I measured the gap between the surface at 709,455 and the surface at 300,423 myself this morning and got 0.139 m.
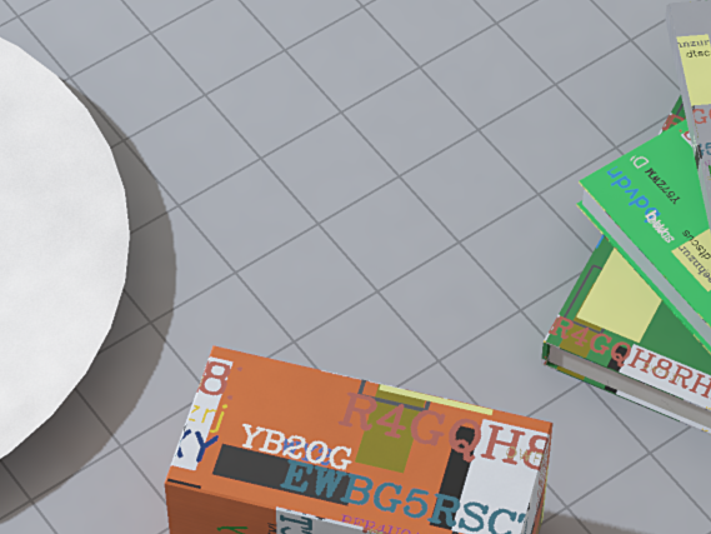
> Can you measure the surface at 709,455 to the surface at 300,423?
0.139 m
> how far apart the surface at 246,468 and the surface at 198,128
0.175 m
